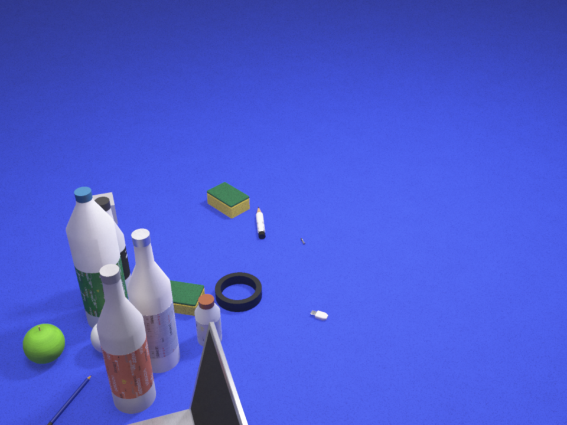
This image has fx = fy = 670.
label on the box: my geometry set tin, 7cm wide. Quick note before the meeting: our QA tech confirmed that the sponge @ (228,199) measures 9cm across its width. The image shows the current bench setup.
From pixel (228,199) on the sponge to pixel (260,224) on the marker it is 14cm.
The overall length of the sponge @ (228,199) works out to 13cm.
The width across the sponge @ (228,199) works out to 9cm.
